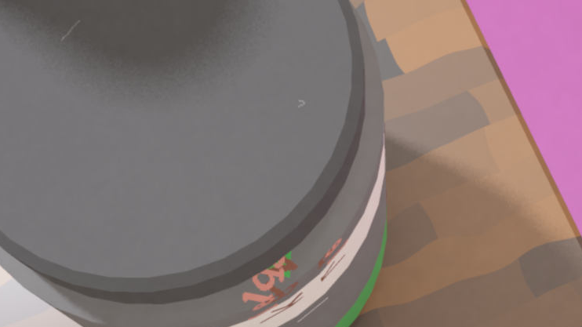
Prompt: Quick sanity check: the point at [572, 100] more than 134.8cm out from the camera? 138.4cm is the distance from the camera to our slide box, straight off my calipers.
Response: no

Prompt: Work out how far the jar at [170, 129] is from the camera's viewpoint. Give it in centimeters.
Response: 20.6cm

